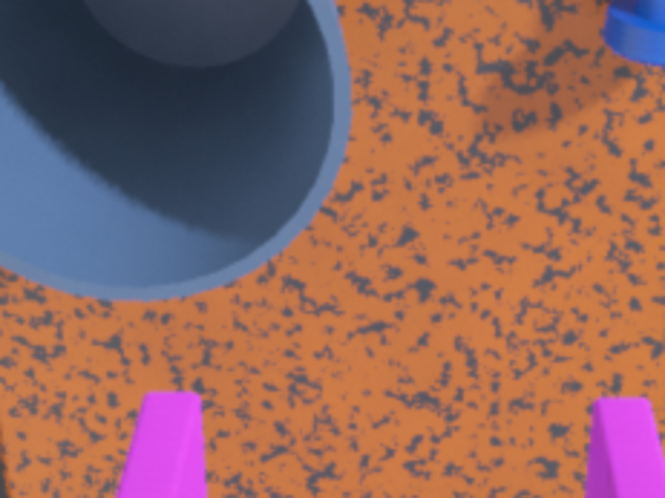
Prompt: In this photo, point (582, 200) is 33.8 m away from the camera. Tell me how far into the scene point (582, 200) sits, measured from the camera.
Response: 33.8 m can't be right. It looks like about 33.8 cm.

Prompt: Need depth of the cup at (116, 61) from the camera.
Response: About 31.9 cm.

